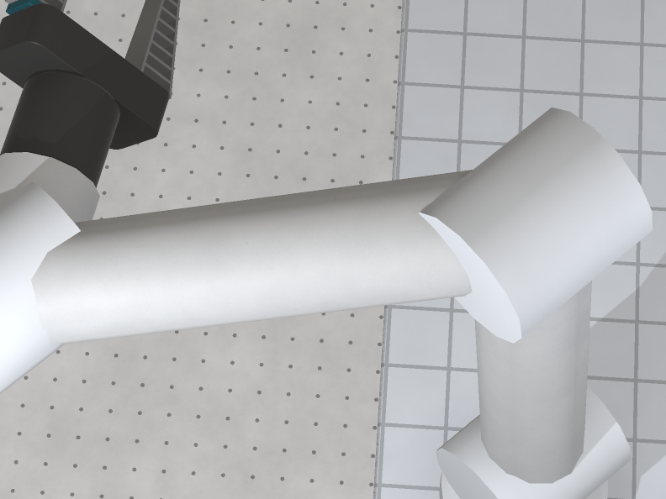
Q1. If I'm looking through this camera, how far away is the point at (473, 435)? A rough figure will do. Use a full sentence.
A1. The distance between the lens and the point at (473, 435) is 1.5 meters.

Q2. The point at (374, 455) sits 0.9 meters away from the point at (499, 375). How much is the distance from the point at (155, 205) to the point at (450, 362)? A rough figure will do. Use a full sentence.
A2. The distance from the point at (155, 205) to the point at (450, 362) is 0.7 meters.

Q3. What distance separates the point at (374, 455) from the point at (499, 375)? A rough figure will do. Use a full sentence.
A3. The 3D distance between the point at (374, 455) and the point at (499, 375) comes to 0.9 meters.

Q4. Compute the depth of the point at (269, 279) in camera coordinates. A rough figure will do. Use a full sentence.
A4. Relative to the camera, the point at (269, 279) sits at a depth of 1.2 meters.

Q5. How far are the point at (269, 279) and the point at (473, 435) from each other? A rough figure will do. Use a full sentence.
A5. A string stretched from the point at (269, 279) to the point at (473, 435) would measure 0.3 meters.

